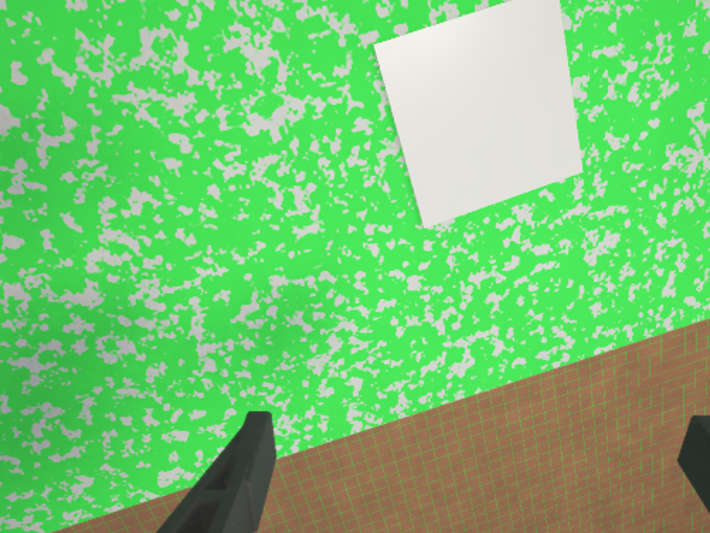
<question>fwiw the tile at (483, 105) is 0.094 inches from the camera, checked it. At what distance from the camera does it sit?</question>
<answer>About 11.7 inches, going by the photo. Is 0.094 inches a typo?</answer>
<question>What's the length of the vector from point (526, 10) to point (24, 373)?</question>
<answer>13.2 inches.</answer>
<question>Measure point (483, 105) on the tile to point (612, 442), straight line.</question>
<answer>49.1 inches.</answer>
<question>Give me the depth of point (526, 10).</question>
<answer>11.2 inches.</answer>
